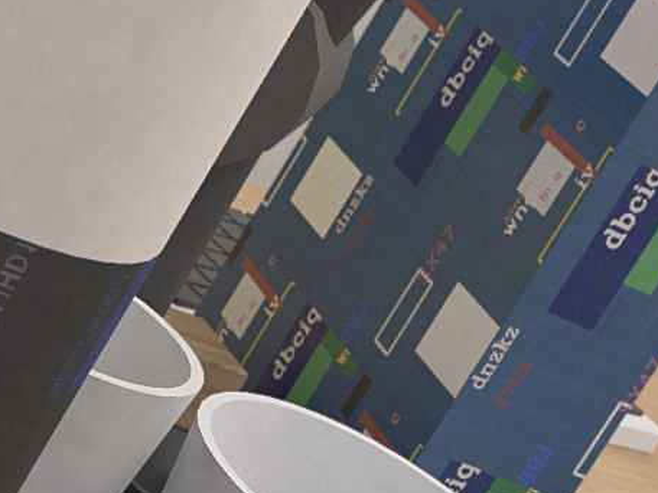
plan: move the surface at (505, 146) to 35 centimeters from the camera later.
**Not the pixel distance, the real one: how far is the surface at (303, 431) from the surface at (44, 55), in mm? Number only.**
201

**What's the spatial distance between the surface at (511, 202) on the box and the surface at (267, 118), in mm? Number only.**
189

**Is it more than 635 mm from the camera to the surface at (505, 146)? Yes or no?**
yes

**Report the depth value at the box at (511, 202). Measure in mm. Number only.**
767

